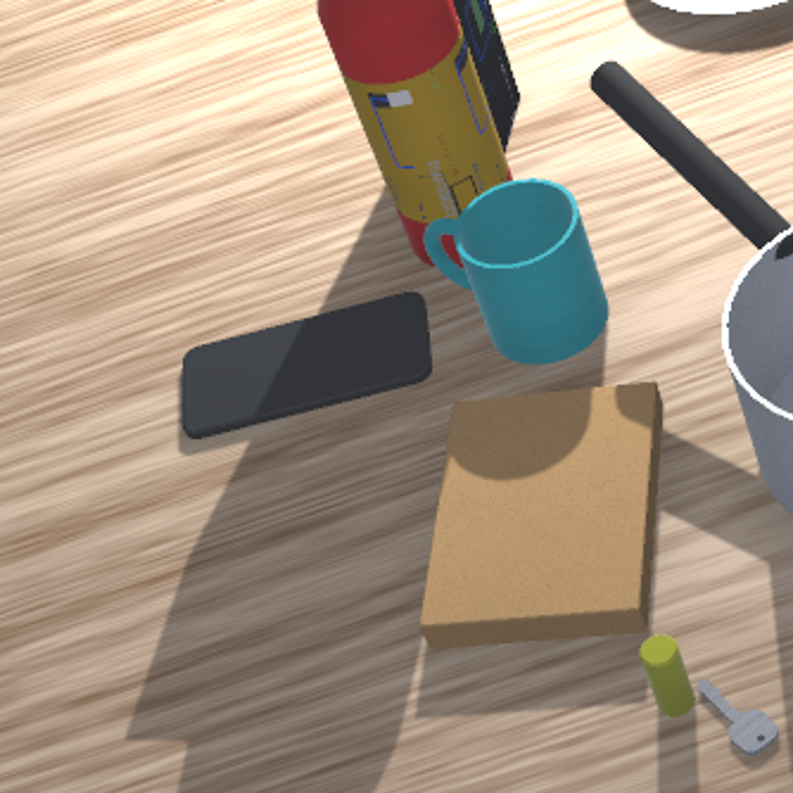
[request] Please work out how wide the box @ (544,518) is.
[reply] 12.6 centimetres.
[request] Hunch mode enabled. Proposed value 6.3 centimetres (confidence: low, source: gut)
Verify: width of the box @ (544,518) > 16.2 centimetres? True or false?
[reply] False.
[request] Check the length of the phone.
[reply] 15.9 centimetres.
